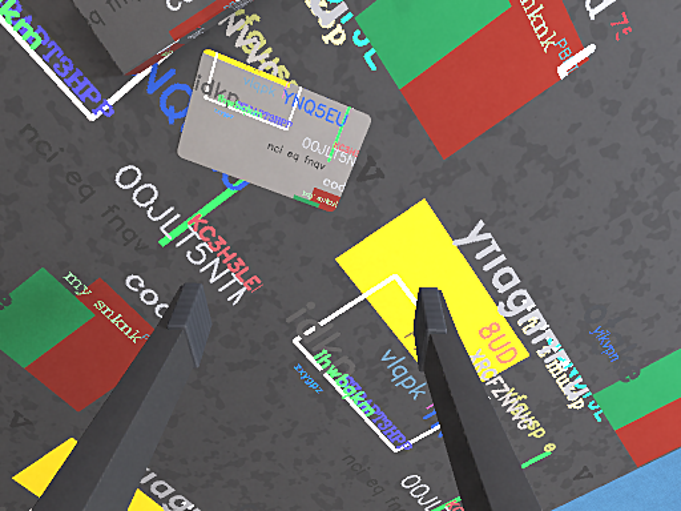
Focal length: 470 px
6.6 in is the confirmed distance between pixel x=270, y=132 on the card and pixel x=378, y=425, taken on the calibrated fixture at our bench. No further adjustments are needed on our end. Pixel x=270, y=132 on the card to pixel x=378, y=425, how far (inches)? 6.6 in
